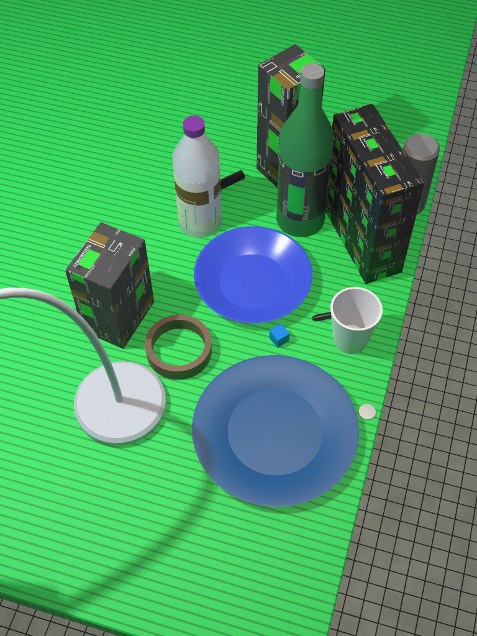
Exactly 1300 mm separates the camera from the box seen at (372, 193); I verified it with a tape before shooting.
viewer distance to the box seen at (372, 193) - 1300 mm
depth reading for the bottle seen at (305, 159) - 1343 mm
